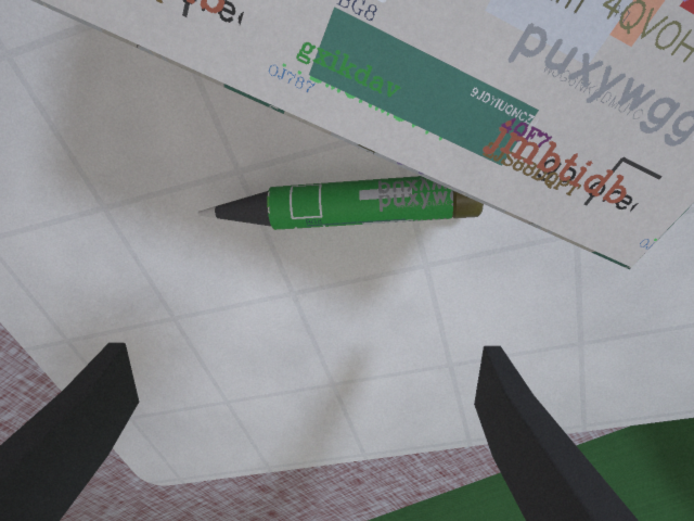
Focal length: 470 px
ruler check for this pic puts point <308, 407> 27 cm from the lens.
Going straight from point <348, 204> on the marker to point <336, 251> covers 3.7 cm.
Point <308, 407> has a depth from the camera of 27 cm.
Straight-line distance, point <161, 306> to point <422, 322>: 13.1 cm.
